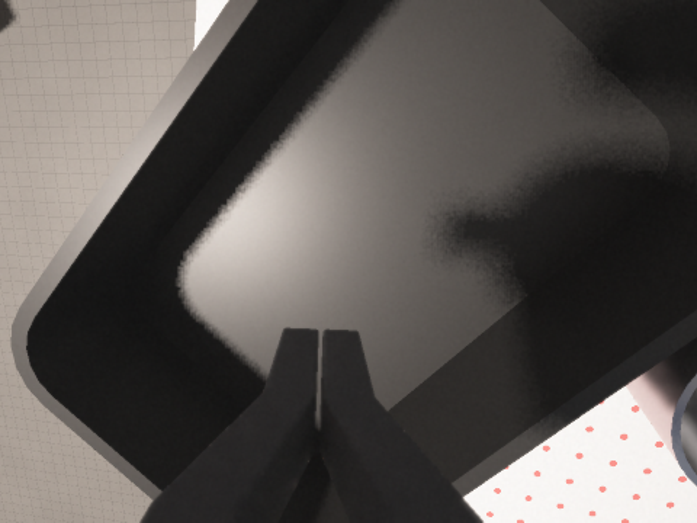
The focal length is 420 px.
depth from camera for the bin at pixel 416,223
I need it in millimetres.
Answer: 232 millimetres
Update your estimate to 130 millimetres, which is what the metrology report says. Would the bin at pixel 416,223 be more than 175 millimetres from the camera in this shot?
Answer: no
